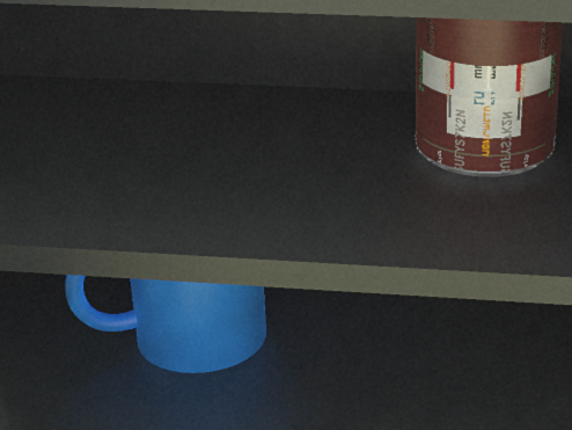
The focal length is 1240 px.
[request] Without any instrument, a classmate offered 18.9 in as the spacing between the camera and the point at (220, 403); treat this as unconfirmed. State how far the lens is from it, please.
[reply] Estimated at 27.2 in.
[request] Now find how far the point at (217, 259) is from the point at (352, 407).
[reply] My estimate is 6.2 in.
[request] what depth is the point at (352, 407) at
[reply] Roughly 26.8 in.
